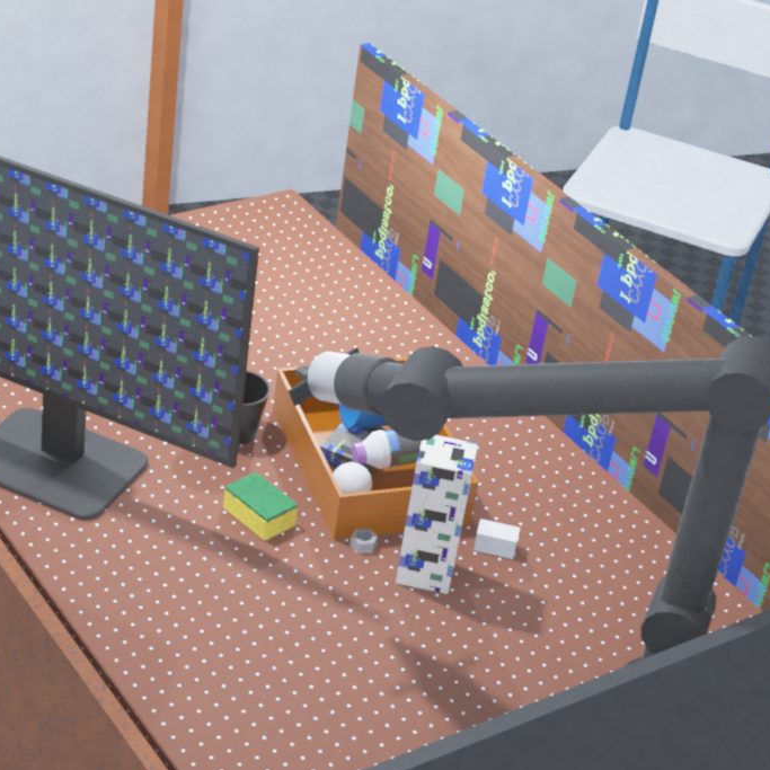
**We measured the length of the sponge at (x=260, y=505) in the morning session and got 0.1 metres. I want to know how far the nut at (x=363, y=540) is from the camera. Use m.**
~2.66 metres

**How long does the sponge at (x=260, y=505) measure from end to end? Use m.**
0.1 metres

